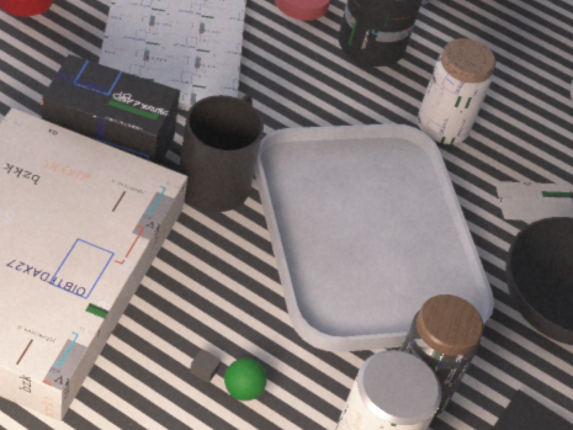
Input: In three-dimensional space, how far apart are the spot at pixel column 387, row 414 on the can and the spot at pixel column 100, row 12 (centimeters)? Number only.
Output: 65.8
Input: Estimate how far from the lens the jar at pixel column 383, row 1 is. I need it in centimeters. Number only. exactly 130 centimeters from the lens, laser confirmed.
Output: 130
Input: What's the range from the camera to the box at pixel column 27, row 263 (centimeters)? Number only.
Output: 106.3
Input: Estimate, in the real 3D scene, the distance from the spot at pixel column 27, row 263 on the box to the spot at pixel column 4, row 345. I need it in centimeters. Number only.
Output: 9
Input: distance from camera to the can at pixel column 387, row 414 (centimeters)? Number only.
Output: 96.2
